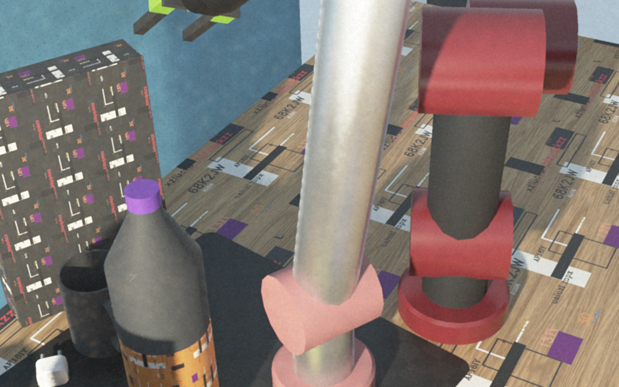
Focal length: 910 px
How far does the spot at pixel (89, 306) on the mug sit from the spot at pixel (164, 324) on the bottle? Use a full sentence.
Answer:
Between the spot at pixel (164, 324) on the bottle and the spot at pixel (89, 306) on the mug, the distance is 8.6 in.
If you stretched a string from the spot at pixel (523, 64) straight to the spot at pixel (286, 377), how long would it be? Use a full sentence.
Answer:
In the real scene, the spot at pixel (523, 64) and the spot at pixel (286, 377) are separated by 16.3 in, point to point.
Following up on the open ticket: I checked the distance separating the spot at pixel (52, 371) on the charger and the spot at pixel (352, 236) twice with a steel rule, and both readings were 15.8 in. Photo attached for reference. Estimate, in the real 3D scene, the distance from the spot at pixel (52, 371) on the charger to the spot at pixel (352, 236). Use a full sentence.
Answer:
From the spot at pixel (52, 371) on the charger to the spot at pixel (352, 236) it is 15.8 in.
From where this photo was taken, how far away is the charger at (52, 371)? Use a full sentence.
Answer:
The range from the camera to the charger at (52, 371) is 39.4 in.
